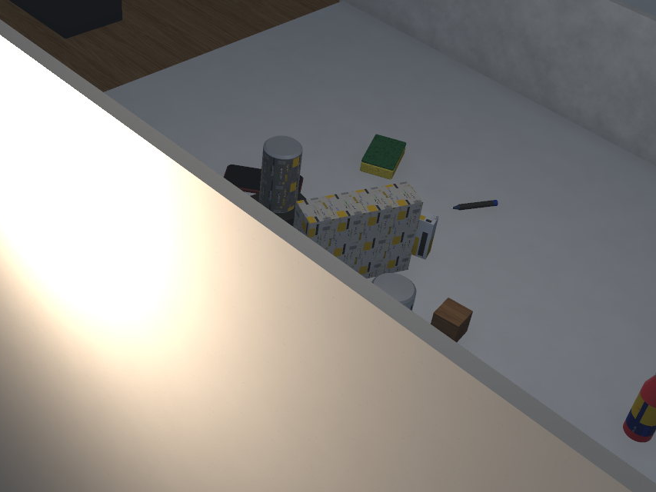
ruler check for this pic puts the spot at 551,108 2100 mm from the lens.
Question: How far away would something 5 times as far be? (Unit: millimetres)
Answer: 10500 mm

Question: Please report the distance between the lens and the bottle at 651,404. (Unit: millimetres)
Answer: About 1340 mm

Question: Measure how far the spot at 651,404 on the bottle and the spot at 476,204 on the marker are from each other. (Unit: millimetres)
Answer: About 573 mm

